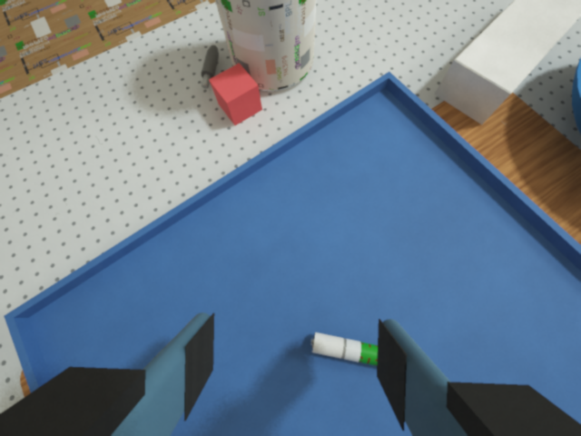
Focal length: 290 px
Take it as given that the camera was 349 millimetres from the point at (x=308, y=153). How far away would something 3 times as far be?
1047 millimetres
